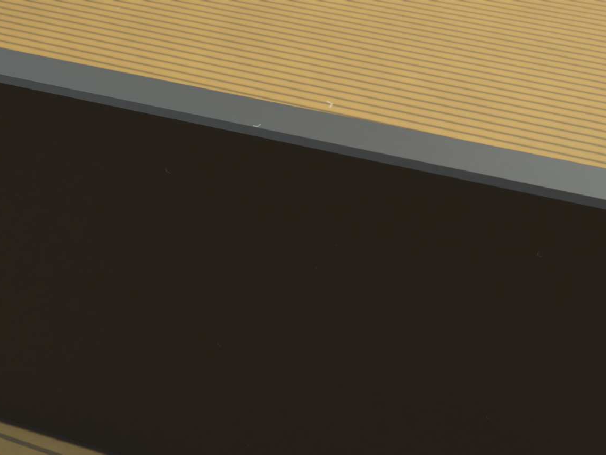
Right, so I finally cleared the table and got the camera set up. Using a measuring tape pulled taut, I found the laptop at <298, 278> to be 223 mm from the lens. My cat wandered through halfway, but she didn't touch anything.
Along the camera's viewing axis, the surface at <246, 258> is 223 mm out.
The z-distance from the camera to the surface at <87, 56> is 742 mm.
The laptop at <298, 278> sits 223 mm from the camera.
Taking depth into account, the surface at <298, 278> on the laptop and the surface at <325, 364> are 48 mm apart.
